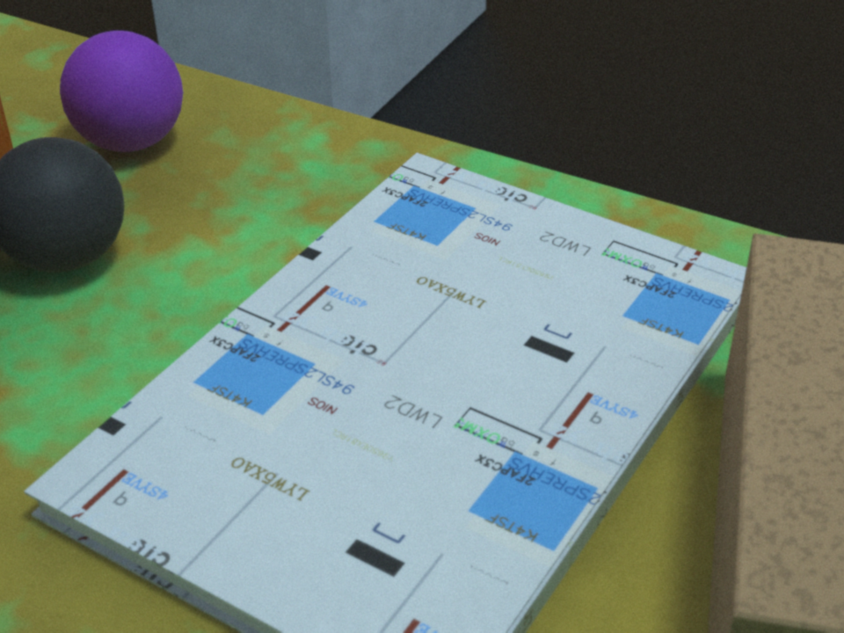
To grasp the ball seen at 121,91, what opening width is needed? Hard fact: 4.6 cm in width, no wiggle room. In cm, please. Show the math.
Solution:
Actual size = 4.6 cm (from the question)
Answer: 4.6 cm
